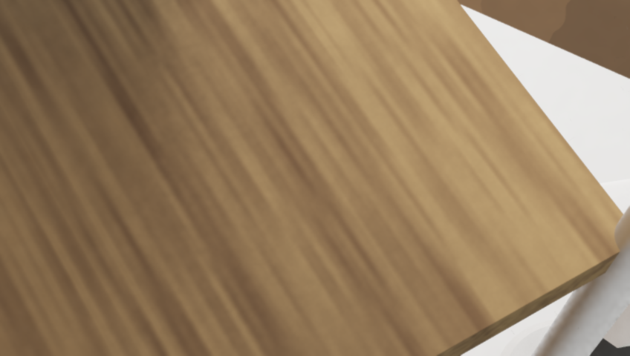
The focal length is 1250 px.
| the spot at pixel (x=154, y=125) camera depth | 14.2 in |
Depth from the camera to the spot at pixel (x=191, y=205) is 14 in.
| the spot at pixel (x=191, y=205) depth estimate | 14 in |
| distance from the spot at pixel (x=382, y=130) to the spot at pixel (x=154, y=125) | 2.7 in |
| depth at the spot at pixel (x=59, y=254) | 13.6 in |
